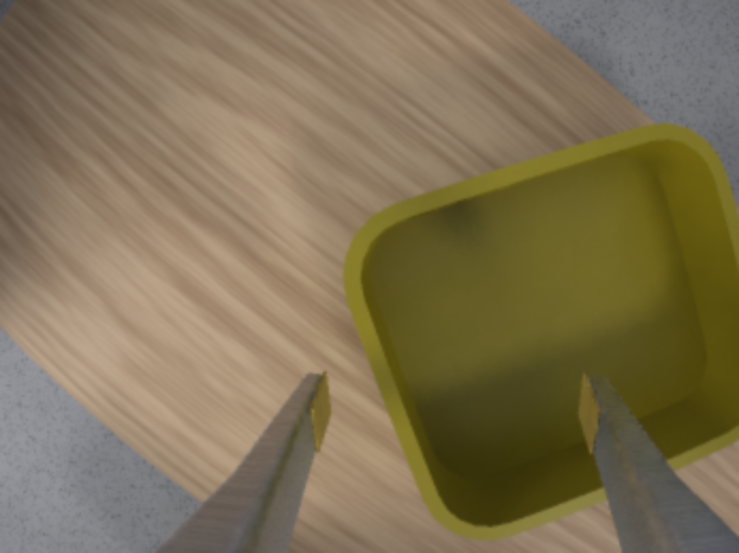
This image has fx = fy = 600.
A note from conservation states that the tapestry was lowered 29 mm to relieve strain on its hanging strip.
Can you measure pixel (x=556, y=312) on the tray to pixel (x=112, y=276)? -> 189 mm
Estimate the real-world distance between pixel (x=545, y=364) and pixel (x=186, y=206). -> 162 mm
